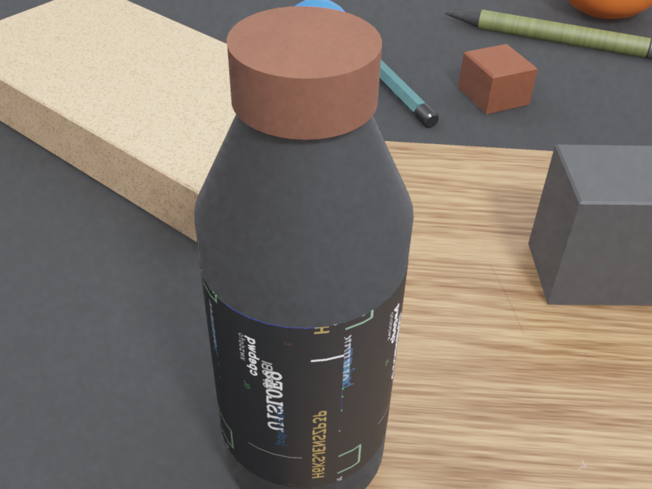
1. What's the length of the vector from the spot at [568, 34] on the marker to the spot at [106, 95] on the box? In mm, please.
269 mm
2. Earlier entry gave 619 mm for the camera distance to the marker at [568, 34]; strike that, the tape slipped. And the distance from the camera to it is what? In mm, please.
436 mm
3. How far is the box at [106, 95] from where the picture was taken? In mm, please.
331 mm
